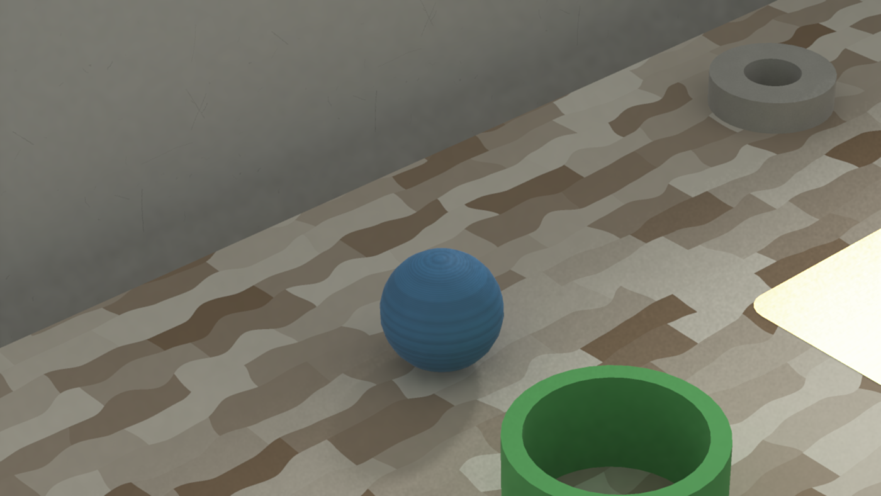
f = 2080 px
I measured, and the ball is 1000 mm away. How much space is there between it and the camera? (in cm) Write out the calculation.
Distance ≈ 100.0 cm (given)
So the depth is 100.0 cm.
